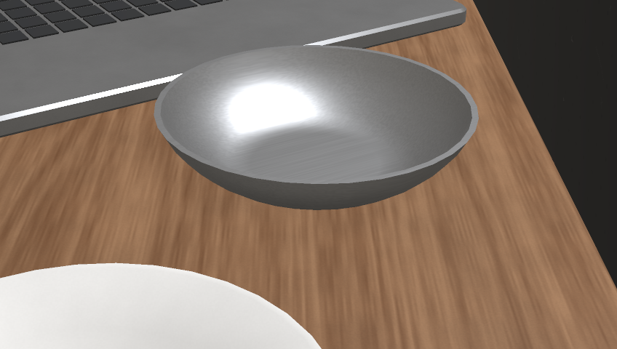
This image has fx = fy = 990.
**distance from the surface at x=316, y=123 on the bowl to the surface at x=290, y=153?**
From the surface at x=316, y=123 on the bowl to the surface at x=290, y=153 it is 35 mm.

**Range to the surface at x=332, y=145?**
The distance between the lens and the surface at x=332, y=145 is 496 mm.

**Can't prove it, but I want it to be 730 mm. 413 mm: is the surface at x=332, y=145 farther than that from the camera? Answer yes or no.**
yes

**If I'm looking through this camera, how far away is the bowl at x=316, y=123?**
Relative to the camera, the bowl at x=316, y=123 sits at a depth of 516 mm.

